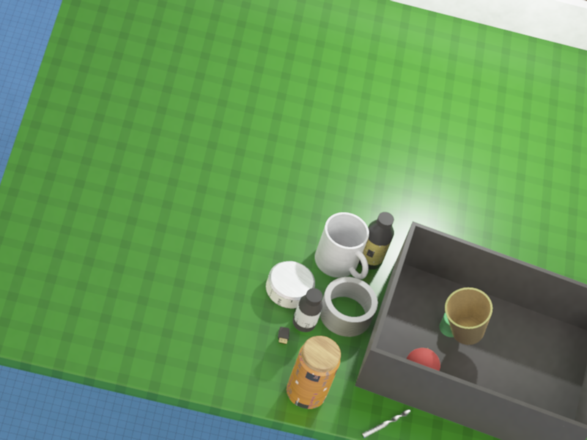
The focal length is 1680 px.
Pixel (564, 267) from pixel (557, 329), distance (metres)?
0.15 meters

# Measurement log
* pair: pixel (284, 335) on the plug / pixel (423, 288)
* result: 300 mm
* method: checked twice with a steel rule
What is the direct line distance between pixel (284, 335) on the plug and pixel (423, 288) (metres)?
0.3 meters

